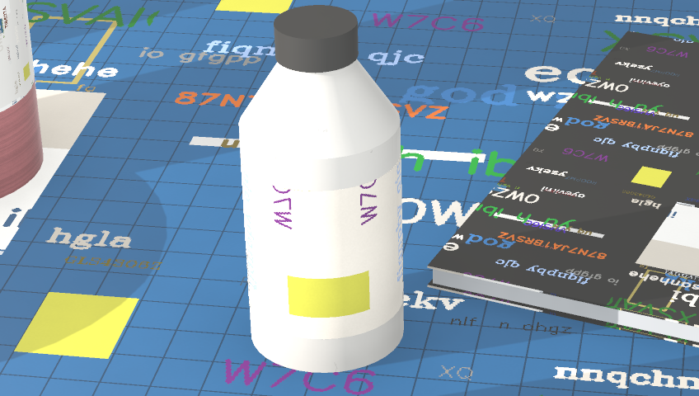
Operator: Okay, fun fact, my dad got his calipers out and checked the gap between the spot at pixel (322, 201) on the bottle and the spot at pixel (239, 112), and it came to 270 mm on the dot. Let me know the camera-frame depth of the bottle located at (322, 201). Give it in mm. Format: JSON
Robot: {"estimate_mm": 837}
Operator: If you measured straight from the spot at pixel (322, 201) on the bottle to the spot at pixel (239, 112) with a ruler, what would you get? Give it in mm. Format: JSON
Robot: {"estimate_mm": 270}
